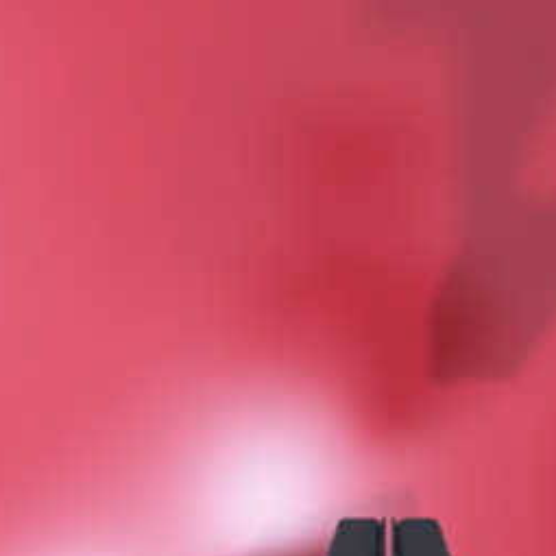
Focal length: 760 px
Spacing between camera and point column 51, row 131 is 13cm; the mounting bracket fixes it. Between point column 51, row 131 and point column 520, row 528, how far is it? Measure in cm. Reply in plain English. It comes to 10.5 cm.
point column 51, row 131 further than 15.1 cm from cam no
